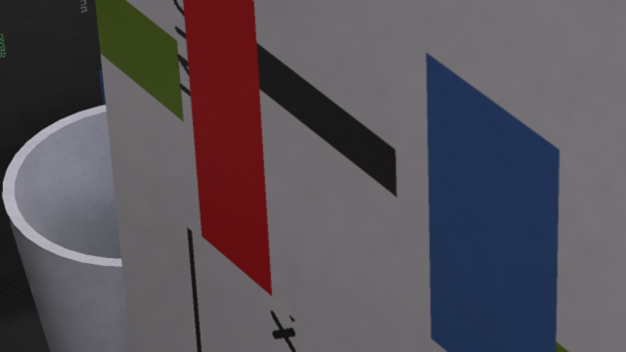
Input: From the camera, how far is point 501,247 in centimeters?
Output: 54.3
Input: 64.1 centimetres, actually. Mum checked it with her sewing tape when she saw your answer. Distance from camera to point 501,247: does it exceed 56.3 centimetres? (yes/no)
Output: yes
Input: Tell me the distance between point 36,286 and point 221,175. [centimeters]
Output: 16.8
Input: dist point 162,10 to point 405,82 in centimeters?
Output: 10.4
